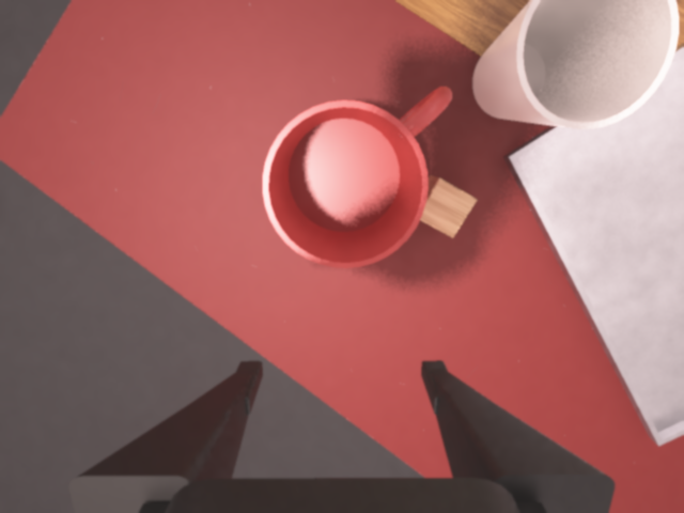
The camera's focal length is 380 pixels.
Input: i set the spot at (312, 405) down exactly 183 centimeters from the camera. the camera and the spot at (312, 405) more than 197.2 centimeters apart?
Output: no
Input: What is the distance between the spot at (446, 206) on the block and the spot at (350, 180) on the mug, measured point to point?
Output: 9 centimeters
